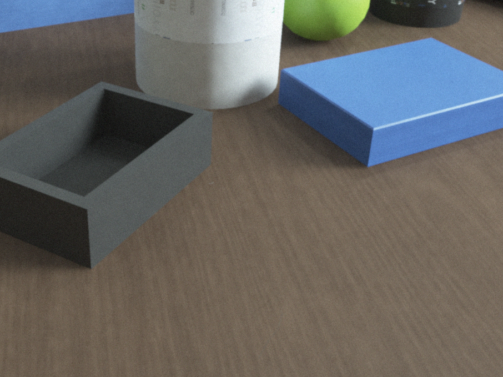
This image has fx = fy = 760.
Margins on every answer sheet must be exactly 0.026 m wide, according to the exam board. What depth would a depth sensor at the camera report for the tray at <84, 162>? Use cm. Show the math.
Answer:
Real size ≈ 11.3 cm
Endpoints: (0, 231), (206, 110)
Apparent size = √((206 - 0)² + (231 - 110)²) = 239 px
Distance = focal length · real size / apparent size = 760 · 11.3 / 239 = 35.9 cm
